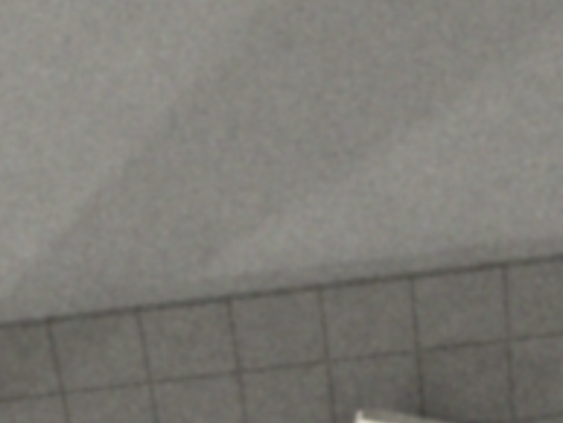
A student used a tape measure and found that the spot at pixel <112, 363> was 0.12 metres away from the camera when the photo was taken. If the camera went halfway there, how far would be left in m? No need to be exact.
0.06 metres

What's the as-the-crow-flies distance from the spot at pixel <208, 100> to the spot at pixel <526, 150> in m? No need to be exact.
0.03 metres

